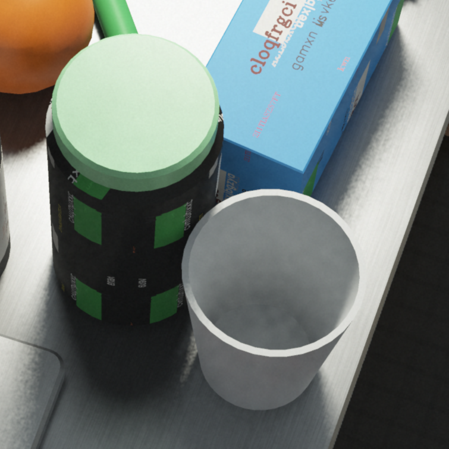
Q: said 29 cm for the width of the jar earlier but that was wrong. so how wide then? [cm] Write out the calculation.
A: Depth ≈ 80.7 cm
Edge pixels: (47, 171), (217, 188)
Apparent span = √((217 - 47)² + (188 - 171)²) = 171 px
Focal length ≈ 1880 px
True span = depth · apparent span / focal length = 80.7 · 171 / 1880 = 7.3 cm
